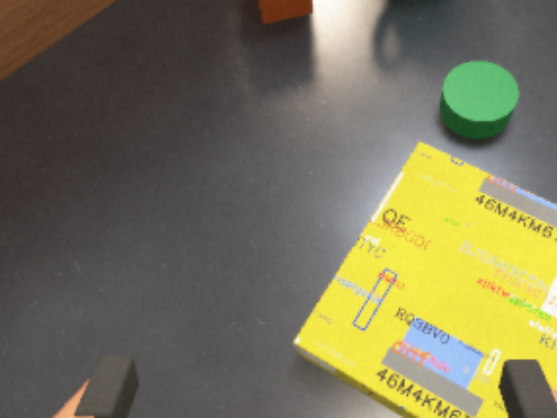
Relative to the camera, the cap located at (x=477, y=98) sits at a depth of 405 millimetres.
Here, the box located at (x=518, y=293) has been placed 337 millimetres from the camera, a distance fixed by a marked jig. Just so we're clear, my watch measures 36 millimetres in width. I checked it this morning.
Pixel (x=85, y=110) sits 465 millimetres from the camera.
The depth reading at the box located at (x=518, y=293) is 337 millimetres.
